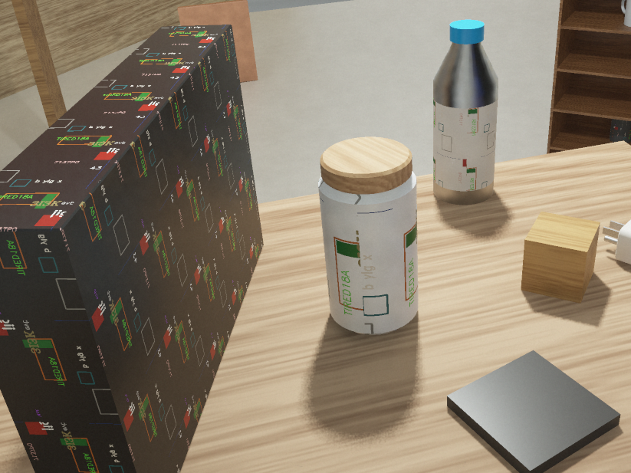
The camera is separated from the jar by 19.4 inches.
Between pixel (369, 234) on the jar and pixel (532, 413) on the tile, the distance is 6.1 inches.
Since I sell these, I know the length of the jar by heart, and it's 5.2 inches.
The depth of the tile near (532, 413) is 16.8 inches.
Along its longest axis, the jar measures 5.2 inches.
